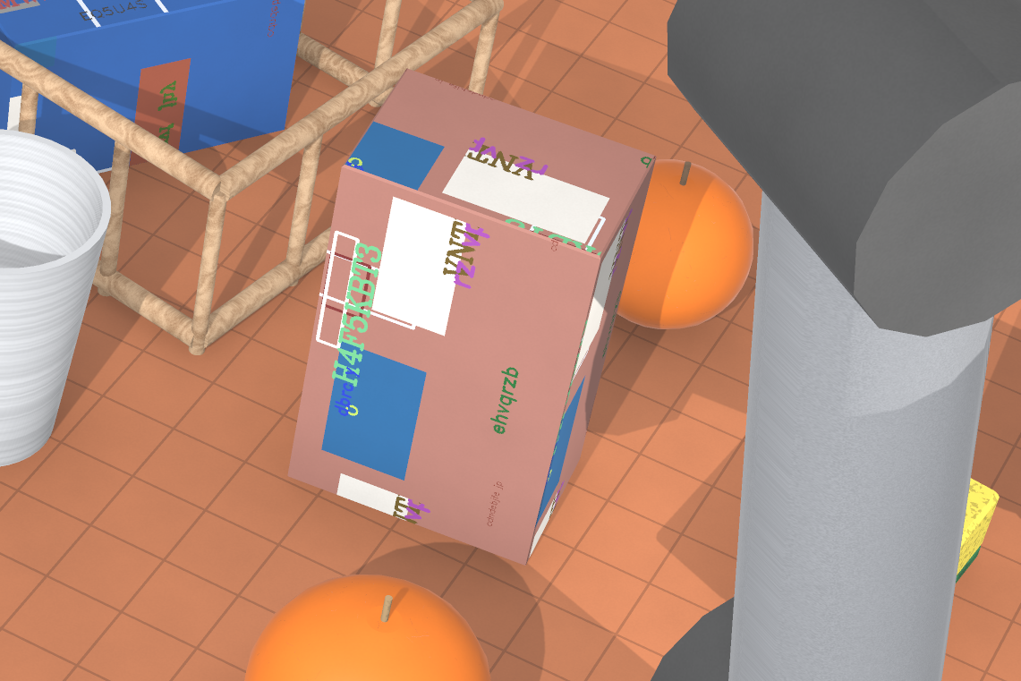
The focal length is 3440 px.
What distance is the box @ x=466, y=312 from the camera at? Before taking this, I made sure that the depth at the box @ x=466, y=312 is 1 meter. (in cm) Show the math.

Distance ~ 100.0 cm (as stated)
So the depth is 100.0 cm.
